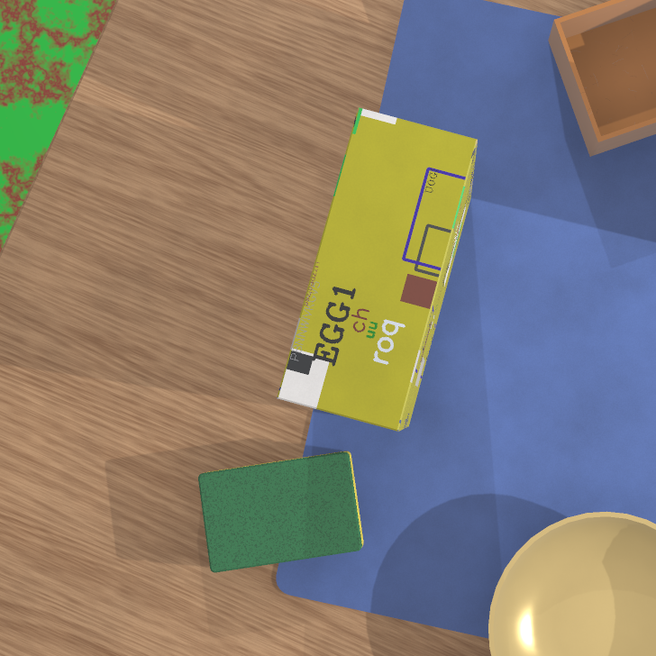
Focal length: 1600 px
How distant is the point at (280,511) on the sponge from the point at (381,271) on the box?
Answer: 9.8 in.
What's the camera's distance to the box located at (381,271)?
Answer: 31.2 in.
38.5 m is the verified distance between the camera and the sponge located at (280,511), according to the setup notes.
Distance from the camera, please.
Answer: I think there's been a mix-up: it looks like 38.5 in, not 38.5 m.
